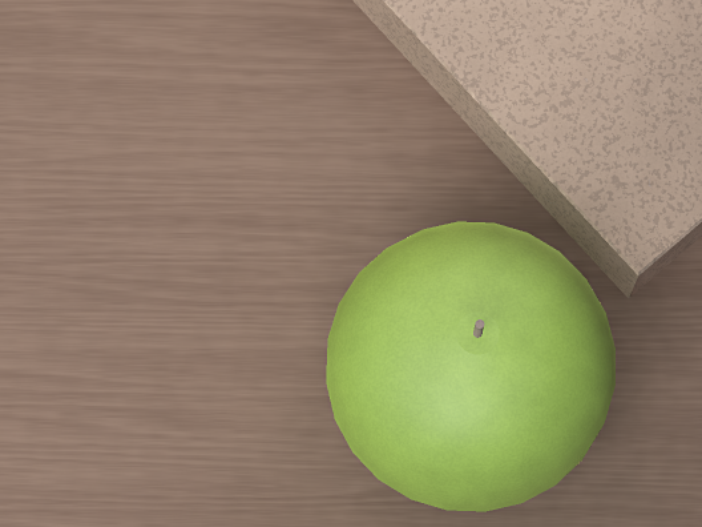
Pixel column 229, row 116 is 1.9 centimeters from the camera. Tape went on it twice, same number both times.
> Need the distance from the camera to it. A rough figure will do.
1.9 centimeters can't be right. It looks like about 77 centimeters.
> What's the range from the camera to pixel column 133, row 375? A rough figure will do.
75 centimeters.
